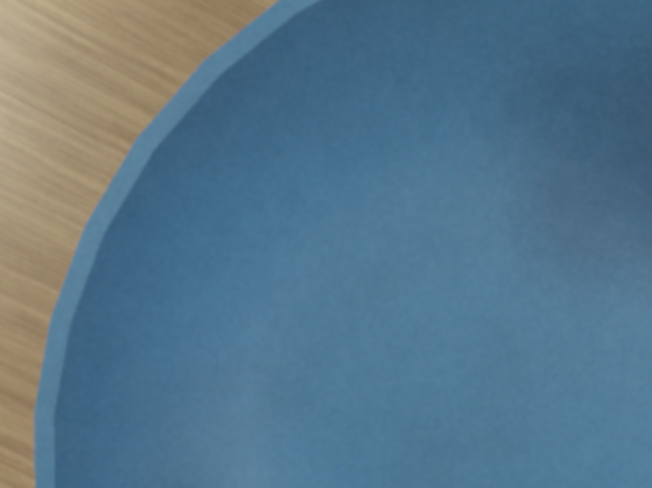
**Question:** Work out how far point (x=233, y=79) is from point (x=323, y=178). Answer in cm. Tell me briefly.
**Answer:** roughly 3.2 centimeters

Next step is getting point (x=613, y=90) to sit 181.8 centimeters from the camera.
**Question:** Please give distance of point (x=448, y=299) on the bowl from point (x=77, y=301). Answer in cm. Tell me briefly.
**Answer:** roughly 7.2 centimeters

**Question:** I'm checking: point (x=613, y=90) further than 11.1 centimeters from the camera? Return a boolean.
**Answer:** True

